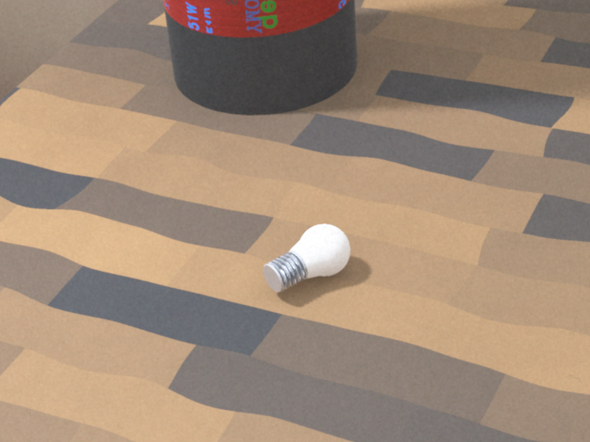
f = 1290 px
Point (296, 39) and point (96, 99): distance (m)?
0.105m
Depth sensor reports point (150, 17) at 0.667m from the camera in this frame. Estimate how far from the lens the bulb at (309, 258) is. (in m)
0.474m
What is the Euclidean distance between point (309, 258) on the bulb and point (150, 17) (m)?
0.24m
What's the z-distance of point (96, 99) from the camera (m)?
0.604m
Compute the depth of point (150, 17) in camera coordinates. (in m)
0.667m
